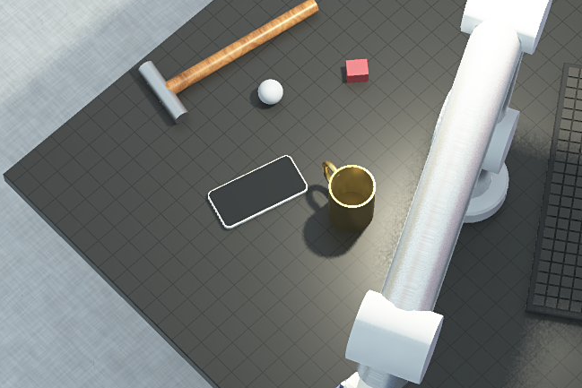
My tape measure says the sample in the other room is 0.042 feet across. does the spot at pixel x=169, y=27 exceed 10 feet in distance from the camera Yes
